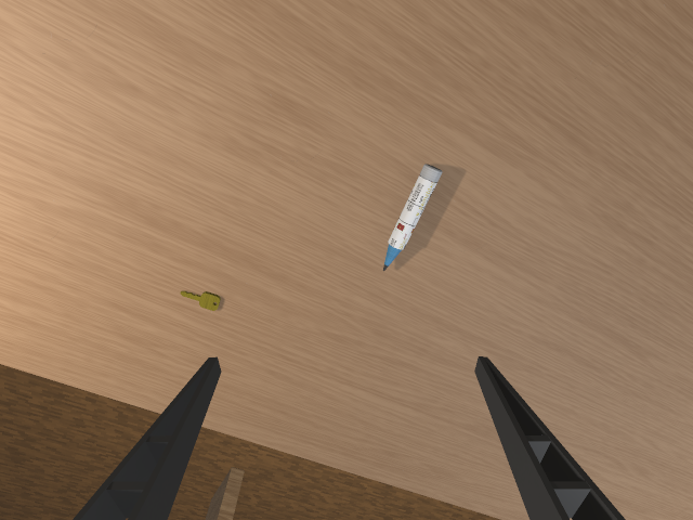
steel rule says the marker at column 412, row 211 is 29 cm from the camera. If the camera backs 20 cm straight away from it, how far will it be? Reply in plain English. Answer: That would be 49 cm.
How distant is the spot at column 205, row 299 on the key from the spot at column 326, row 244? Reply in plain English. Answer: I get 13.7 cm.
